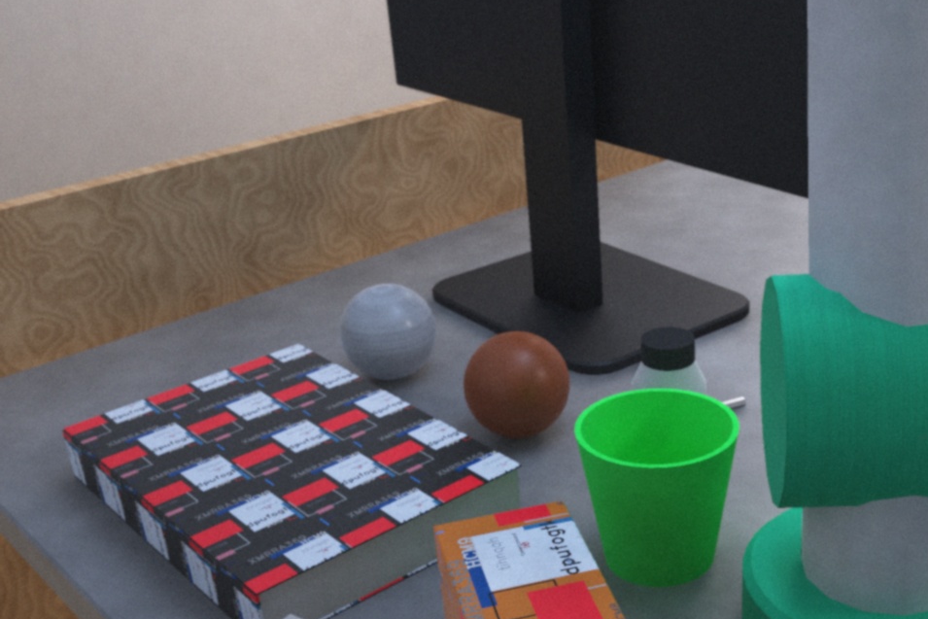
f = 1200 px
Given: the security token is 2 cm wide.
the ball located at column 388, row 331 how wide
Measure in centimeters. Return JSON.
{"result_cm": 6.5}

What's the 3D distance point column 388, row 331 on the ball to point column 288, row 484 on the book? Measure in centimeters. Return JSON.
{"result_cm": 17.5}

